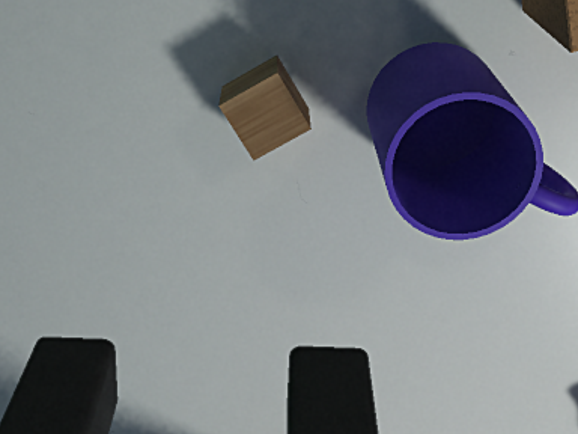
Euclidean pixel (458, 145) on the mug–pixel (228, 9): 0.13 m
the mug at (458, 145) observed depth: 0.47 m
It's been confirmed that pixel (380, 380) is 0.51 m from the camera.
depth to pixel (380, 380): 0.51 m
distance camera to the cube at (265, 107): 0.41 m
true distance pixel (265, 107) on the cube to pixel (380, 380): 0.18 m
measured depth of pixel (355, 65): 0.43 m
